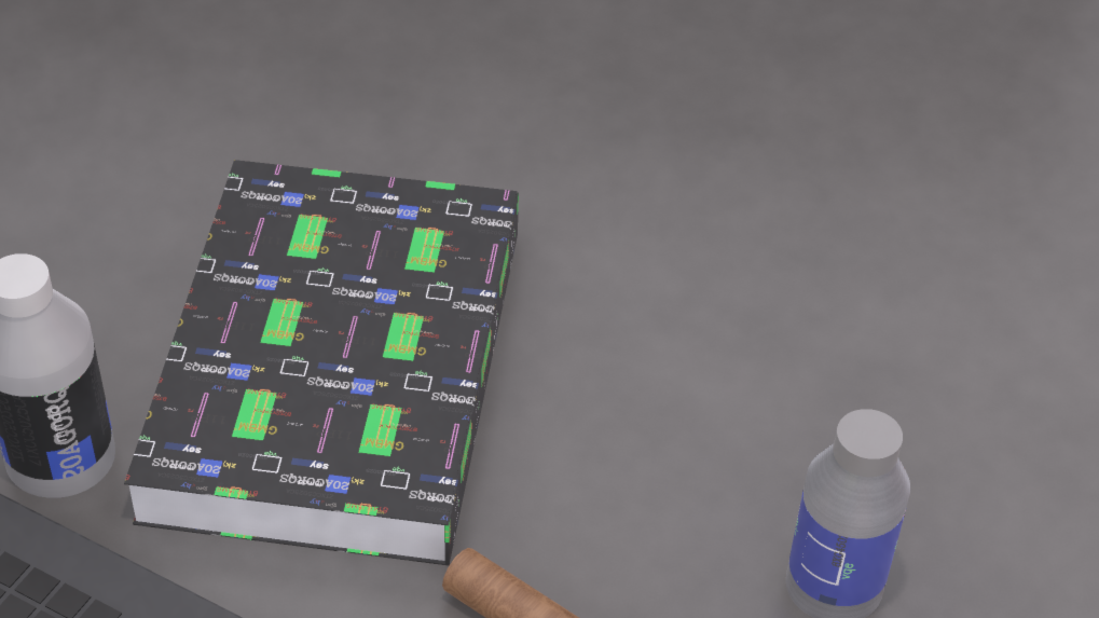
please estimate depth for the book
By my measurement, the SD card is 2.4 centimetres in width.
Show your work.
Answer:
Real size ≈ 16.9 cm
Edges: (177, 327), (484, 391)
Size in pixels = √((484 − 177)² + (391 − 327)²) = 314 px
Focal length ≈ 2060 px
Distance = focal length × real size ÷ size in pixels = 2060 × 16.9 ÷ 314 = 110.9 cm
